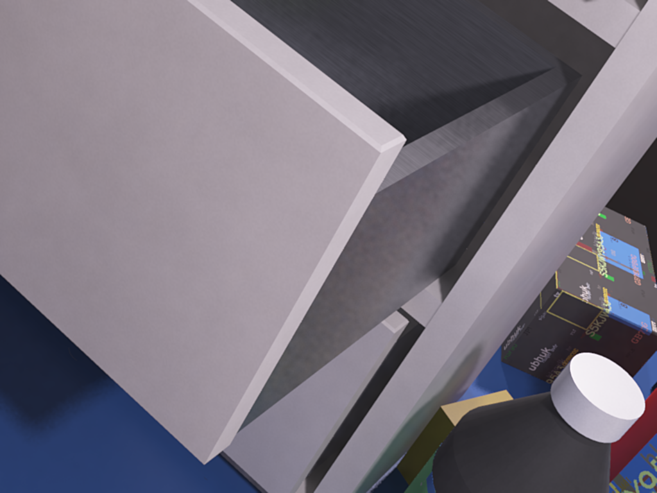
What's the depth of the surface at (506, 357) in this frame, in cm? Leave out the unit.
65.1
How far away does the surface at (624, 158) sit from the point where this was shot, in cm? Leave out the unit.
45.2
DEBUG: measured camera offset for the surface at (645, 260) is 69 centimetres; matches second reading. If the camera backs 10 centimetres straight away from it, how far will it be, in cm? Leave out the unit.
79
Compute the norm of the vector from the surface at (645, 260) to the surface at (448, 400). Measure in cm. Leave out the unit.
20.7
